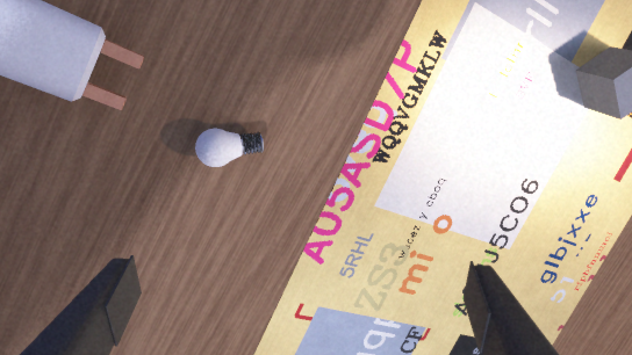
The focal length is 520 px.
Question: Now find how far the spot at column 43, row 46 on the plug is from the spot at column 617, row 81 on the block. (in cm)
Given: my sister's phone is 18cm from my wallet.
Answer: 33.1cm

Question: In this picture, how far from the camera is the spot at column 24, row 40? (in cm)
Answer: 22.1cm

